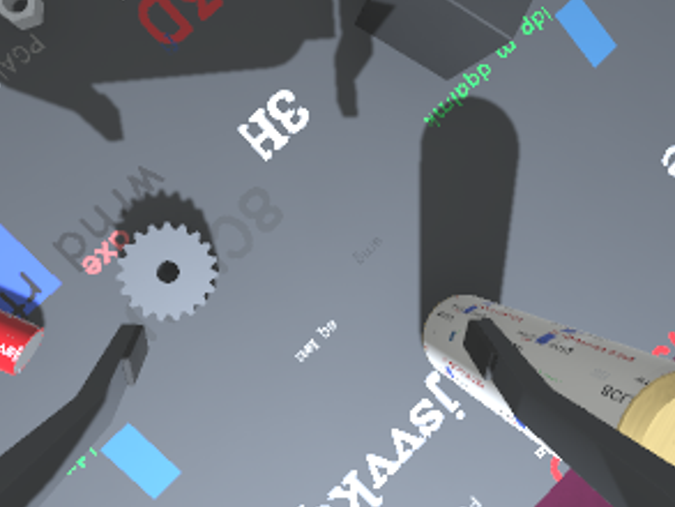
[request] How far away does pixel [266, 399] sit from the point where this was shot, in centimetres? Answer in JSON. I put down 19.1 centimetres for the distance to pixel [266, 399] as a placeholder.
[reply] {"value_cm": 24.7}
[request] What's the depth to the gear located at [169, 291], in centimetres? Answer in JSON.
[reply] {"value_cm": 20.3}
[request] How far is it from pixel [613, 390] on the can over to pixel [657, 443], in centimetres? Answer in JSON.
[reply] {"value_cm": 1.7}
